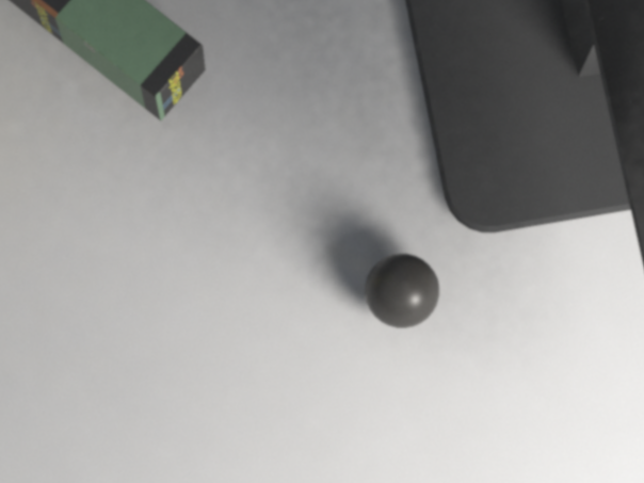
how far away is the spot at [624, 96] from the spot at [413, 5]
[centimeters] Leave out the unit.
20
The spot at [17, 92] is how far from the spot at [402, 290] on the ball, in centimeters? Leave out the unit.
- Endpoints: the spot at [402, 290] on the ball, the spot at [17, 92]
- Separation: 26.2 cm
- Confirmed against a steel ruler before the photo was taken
26.2
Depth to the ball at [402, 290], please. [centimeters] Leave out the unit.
106.8
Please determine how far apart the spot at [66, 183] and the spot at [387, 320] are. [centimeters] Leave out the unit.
20.7
